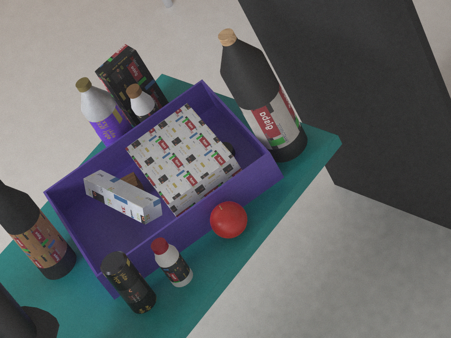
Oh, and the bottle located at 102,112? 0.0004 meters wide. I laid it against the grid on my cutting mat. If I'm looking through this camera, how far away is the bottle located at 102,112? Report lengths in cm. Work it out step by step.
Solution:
0.0004 meters can't be right, so I'll go by the picture.
True size: about 6.8 cm
Opposite edges: (86, 117), (113, 98)
Size in the image = sqrt((113 - 86)^2 + (117 - 98)^2) = 33 px
Focal length: about 1220 px
Depth = focal length * true size / size in the image = 1220 * 6.8 / 33 = 251.4 cm
